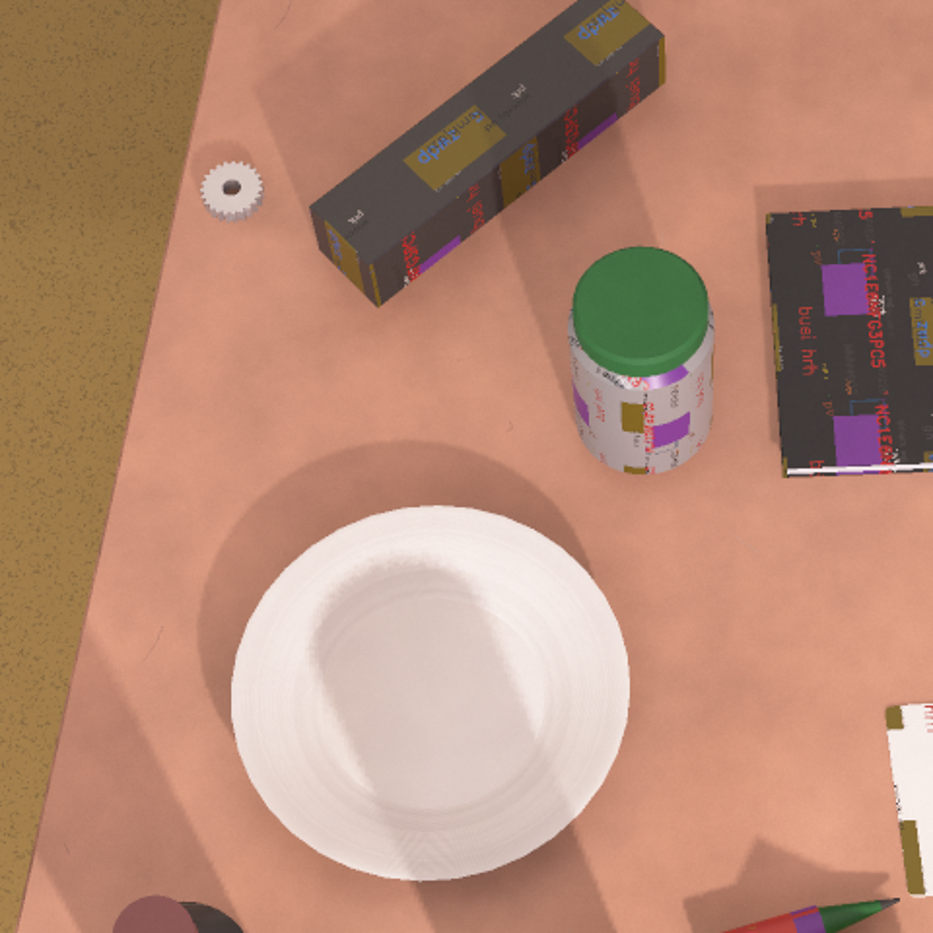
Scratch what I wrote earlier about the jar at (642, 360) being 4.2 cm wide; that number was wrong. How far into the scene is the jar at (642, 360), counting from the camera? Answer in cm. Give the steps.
Physical size ≈ 6.1 cm
Opposite edges: (570, 360), (712, 360)
Size in pixels = 712 − 570 = 142 px
Focal length ≈ 2650 px
Depth = focal length × physical size / size in pixels = 2650 × 6.1 / 142 = 113.8 cm
